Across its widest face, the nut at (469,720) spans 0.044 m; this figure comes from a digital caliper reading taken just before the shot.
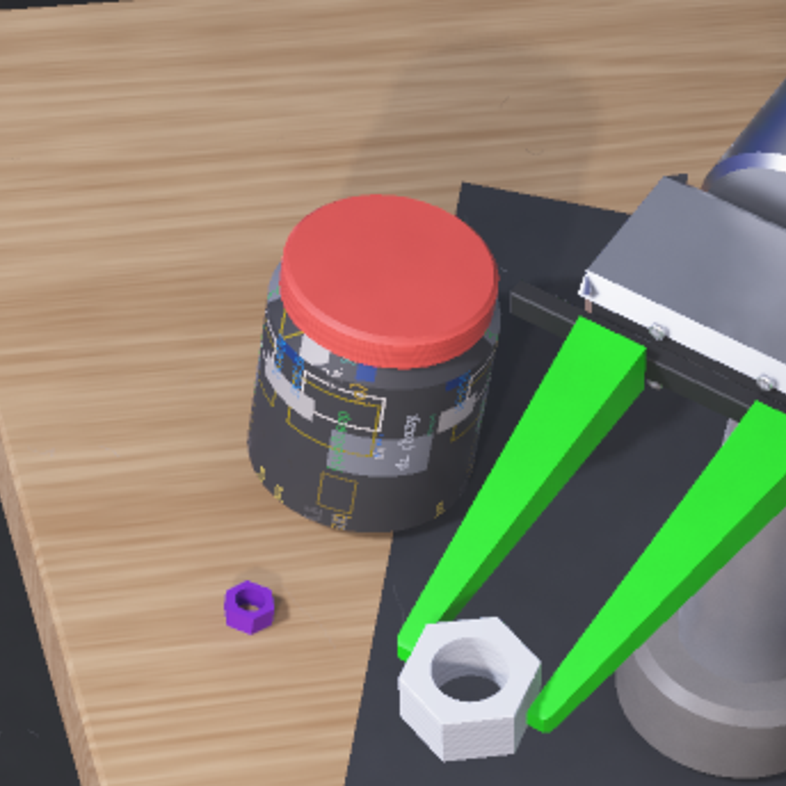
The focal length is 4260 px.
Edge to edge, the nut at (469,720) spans 0.044 m.
